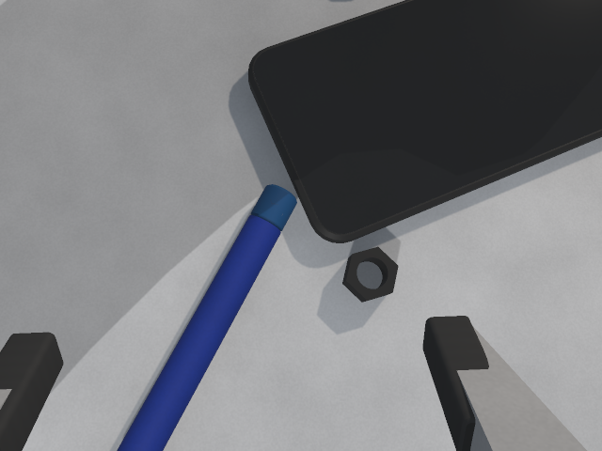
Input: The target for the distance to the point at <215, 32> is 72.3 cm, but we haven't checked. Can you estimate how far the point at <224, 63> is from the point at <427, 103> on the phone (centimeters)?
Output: 7.6
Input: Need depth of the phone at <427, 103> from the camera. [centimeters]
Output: 19.7
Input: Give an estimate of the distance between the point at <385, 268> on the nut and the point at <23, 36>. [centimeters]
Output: 15.5
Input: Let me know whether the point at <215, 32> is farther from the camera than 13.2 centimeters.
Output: Yes.
